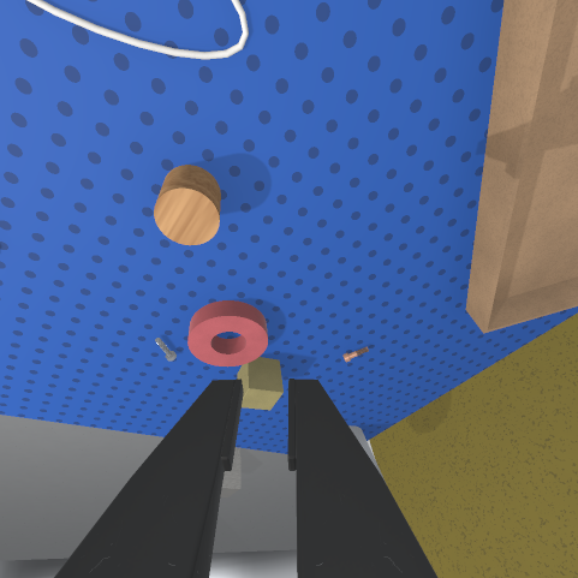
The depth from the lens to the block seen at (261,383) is 31 centimeters.
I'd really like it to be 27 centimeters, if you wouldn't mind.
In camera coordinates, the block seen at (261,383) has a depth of 31 centimeters.
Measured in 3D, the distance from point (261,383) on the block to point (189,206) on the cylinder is 19 centimeters.
